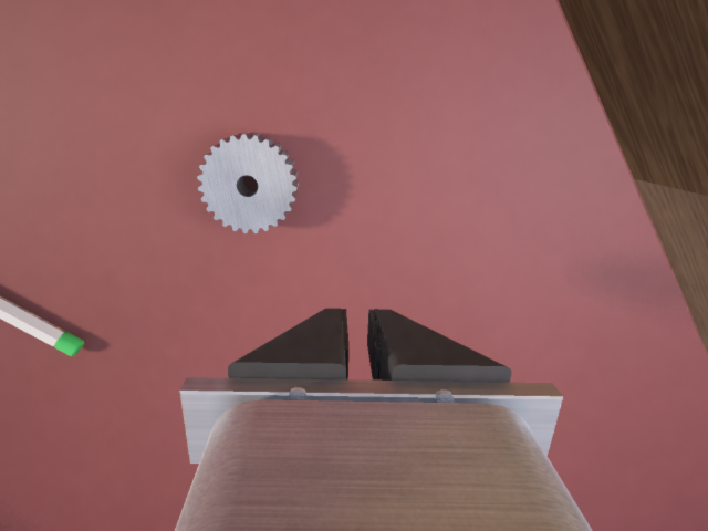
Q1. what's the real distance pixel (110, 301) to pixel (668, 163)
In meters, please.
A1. 0.926 m

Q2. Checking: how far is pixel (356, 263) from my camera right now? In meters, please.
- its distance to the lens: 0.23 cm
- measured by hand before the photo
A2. About 0.234 m, going by the photo. Is 0.23 cm a typo?

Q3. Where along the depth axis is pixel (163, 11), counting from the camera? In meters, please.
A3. 0.183 m

